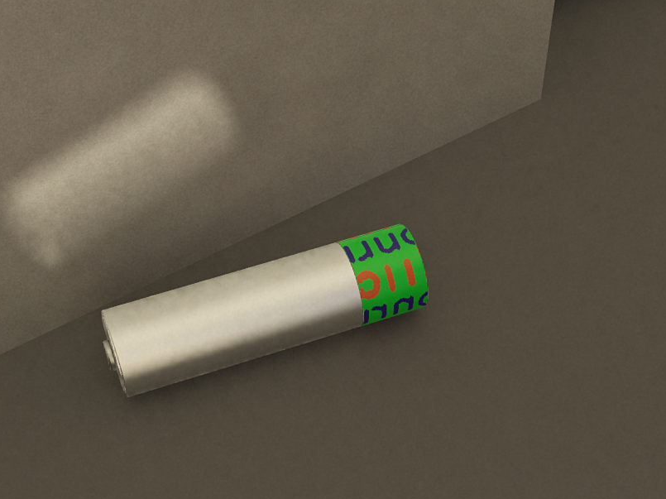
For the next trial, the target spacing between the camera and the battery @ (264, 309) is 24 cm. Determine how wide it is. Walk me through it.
Depth: about 27.6 cm
Endpoints: (251, 267), (277, 351)
Size in pixels = sqrt((277 - 251)^2 + (351 - 267)^2) = 88 px
Focal length: about 1360 px
True size = depth * size in pixels / focal length = 27.6 * 88 / 1360 = 1.8 cm
